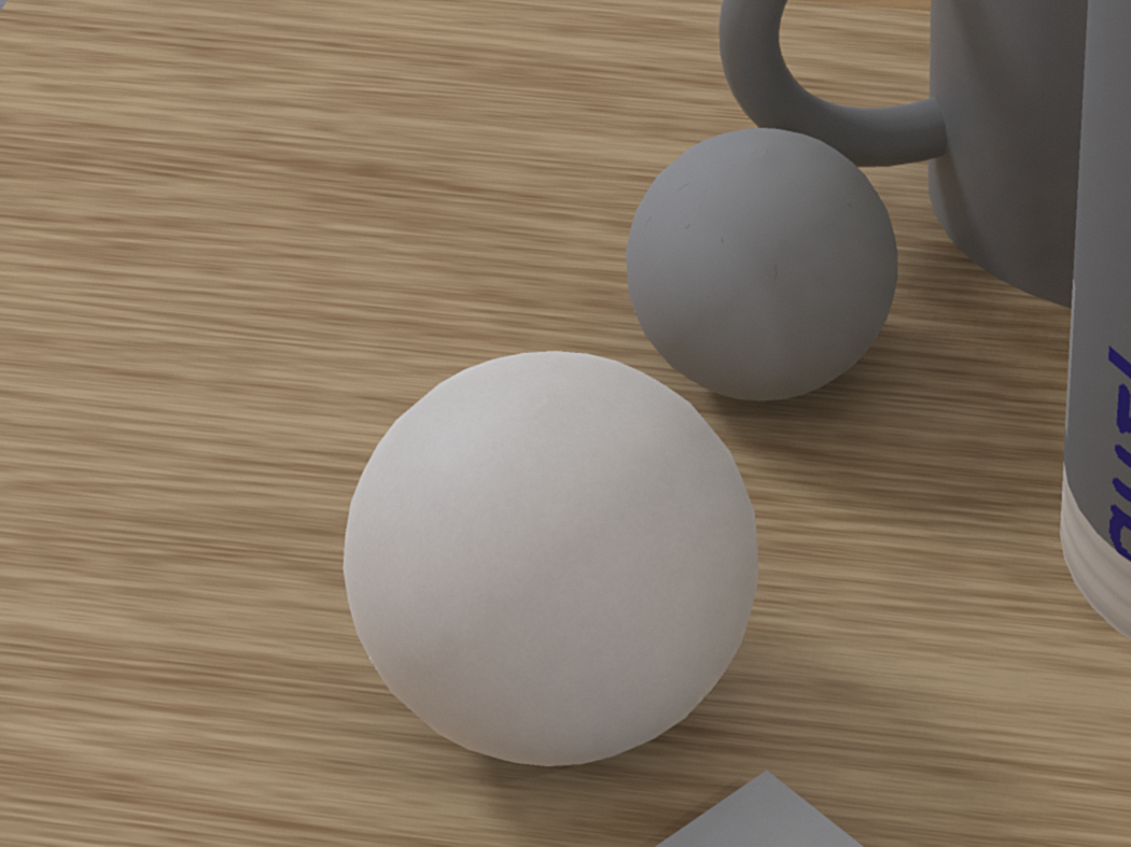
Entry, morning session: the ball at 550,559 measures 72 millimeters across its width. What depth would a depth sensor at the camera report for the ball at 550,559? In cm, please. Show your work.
Actual size ≈ 7.2 cm, as given
Opposite edges: (344, 558), (757, 558)
Size in the image = 757 − 344 = 413 px
Focal length ≈ 3010 px
Depth = focal length × actual size ÷ size in the image = 3010 × 7.2 ÷ 413 = 52.5 cm
